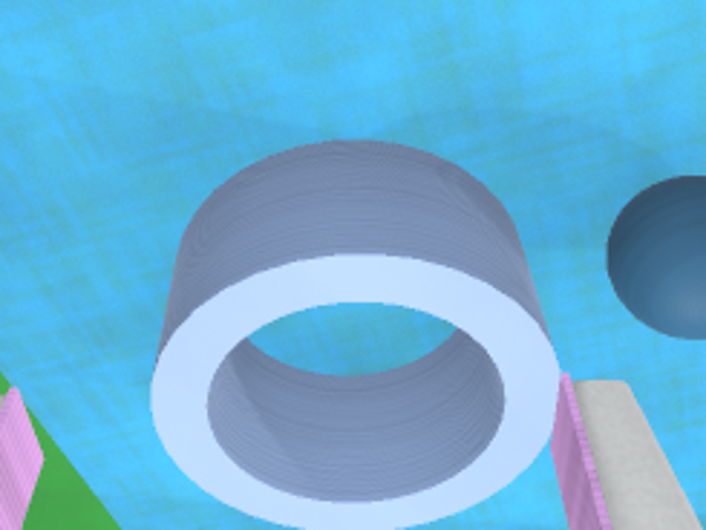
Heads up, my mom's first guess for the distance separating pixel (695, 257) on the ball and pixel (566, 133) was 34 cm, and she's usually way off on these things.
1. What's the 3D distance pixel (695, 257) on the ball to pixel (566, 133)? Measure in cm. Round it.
approx. 5 cm
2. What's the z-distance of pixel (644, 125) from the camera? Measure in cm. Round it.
approx. 24 cm
